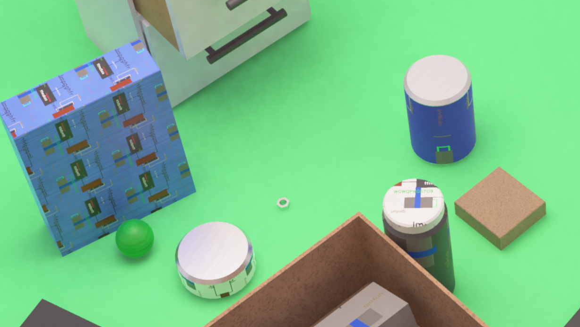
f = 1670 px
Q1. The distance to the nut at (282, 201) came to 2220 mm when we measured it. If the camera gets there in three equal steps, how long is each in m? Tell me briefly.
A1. That comes to 0.74 m.

